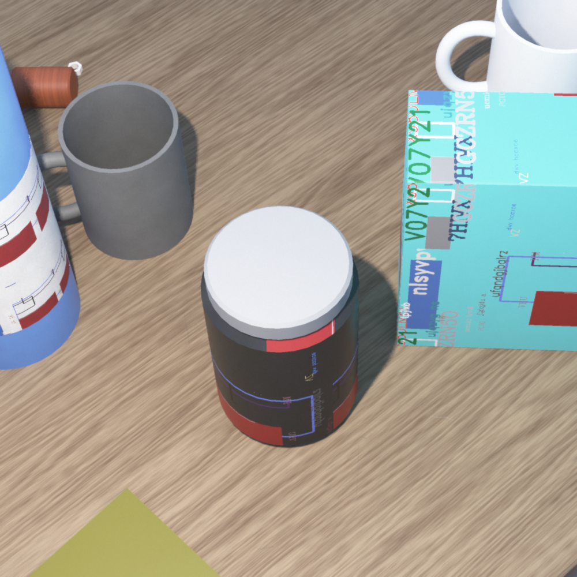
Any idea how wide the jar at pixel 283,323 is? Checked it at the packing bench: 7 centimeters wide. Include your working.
True size ~ 7.0 cm (given)
No estimate is needed, so the answer is 7.0 cm.
